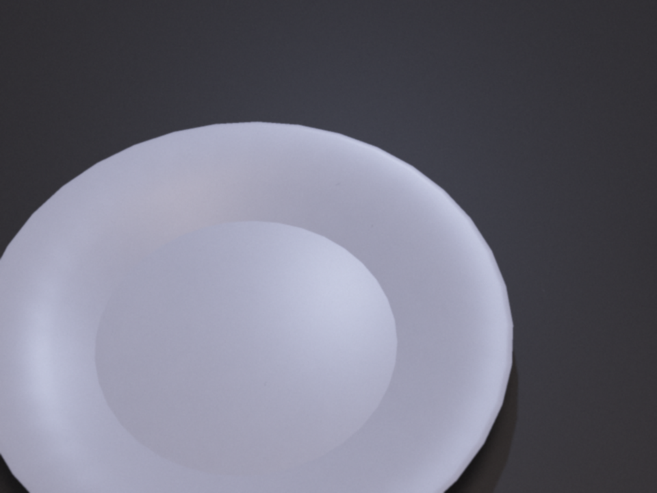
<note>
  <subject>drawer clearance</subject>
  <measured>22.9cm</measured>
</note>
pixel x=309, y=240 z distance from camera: 64.1cm
